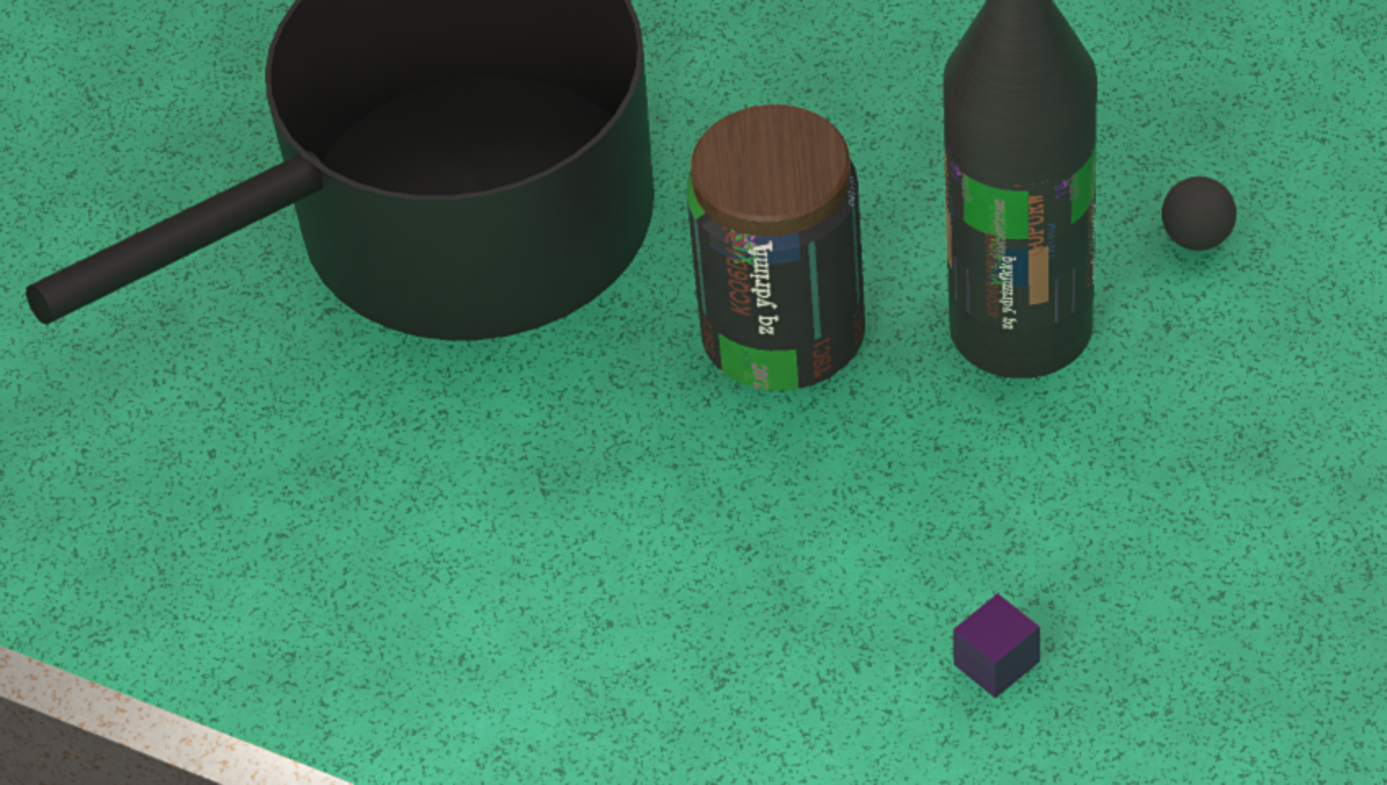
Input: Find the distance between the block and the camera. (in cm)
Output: 193 centimetres.
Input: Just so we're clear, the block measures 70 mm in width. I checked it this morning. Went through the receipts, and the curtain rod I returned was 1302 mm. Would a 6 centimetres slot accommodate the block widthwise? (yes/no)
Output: No.
